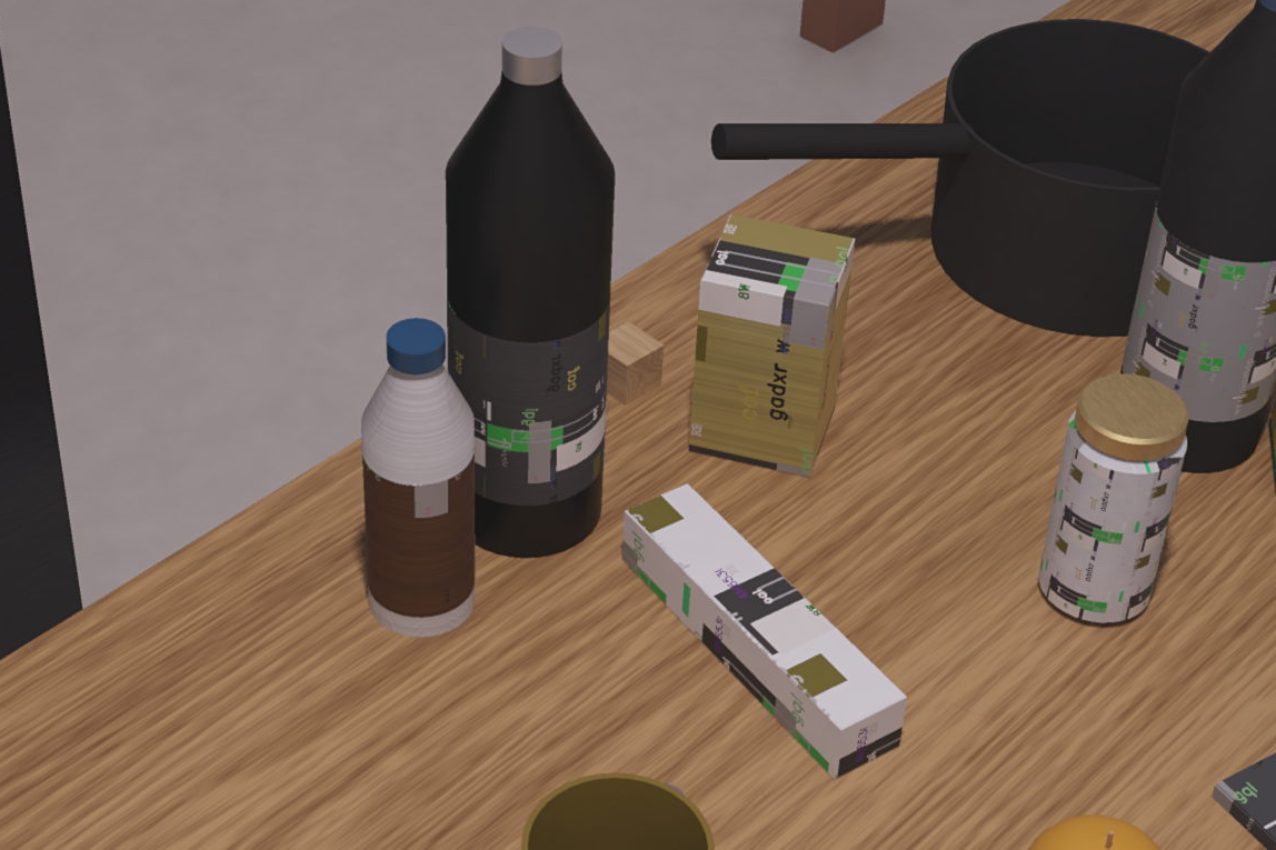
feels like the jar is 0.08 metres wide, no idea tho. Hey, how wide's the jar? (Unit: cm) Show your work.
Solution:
Depth ≈ 128.7 cm
Endpoints: (1056, 485), (1170, 511)
Apparent span = √((1170 - 1056)² + (511 - 485)²) = 117 px
Focal length ≈ 2420 px
Real span = depth · apparent span / focal length = 128.7 · 117 / 2420 = 6.2 cm
